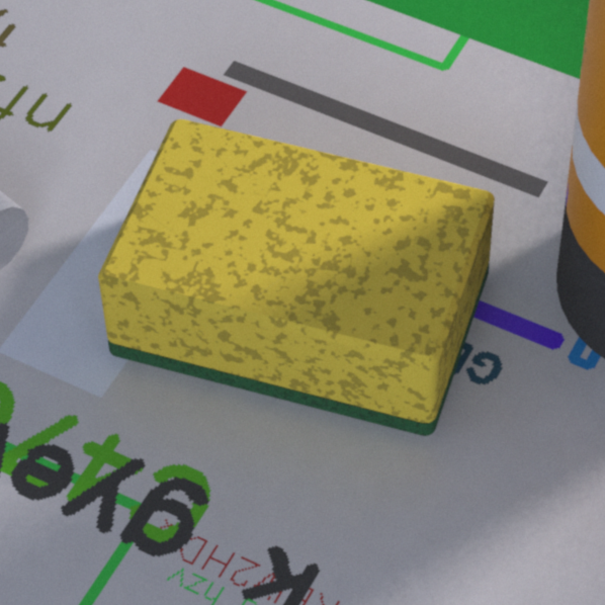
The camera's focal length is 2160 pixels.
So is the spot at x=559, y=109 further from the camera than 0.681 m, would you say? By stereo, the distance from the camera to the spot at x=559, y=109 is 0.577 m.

no

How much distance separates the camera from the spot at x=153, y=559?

around 0.497 m

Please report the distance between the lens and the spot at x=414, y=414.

around 0.508 m

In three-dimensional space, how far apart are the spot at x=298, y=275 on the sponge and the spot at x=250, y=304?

around 0.014 m

